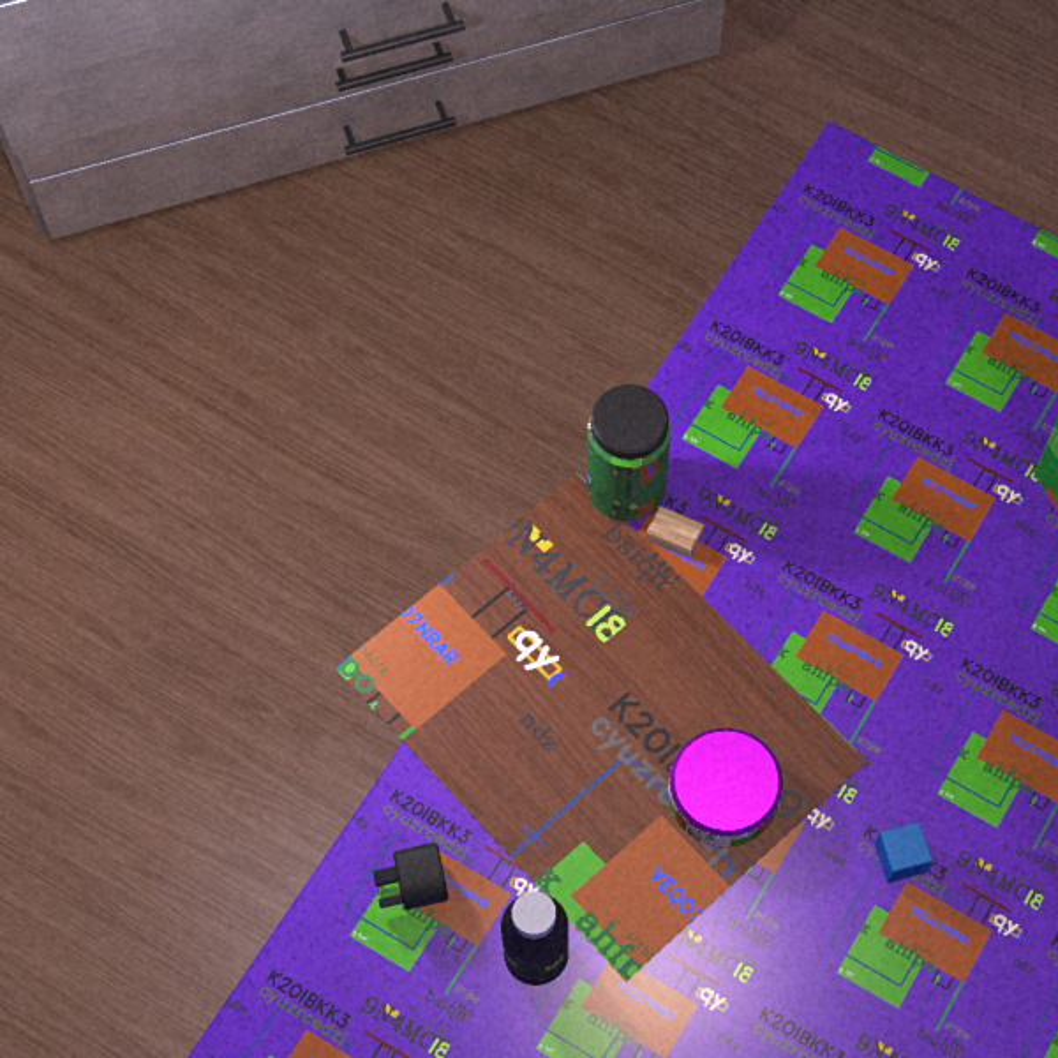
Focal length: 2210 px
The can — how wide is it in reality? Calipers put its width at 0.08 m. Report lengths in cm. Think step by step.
True size: about 8.0 cm (as stated)
Answer: 8.0 cm
